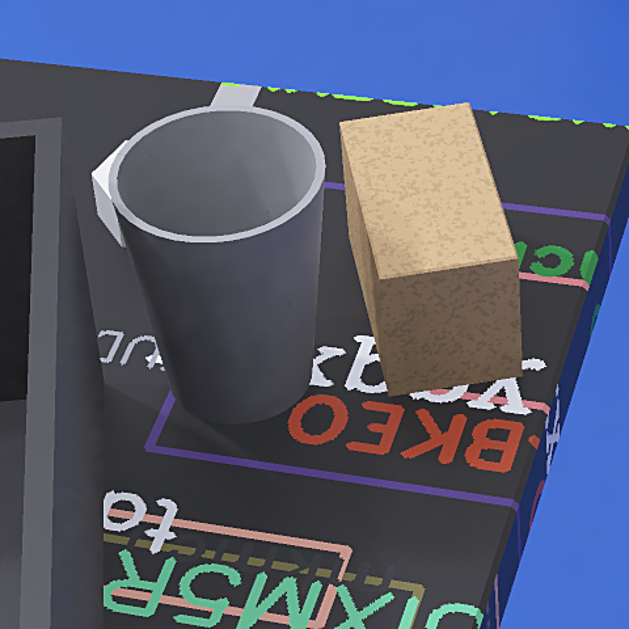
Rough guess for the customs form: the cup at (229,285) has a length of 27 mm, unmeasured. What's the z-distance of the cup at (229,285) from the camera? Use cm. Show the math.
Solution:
Physical span ≈ 10.9 cm
Opposite edges: (196, 108), (288, 406)
Span in pixels = √((288 - 196)² + (406 - 108)²) = 312 px
Focal length ≈ 2990 px
Distance from the camera = focal length · physical span / span in pixels = 2990 · 10.9 / 312 = 104.5 cm
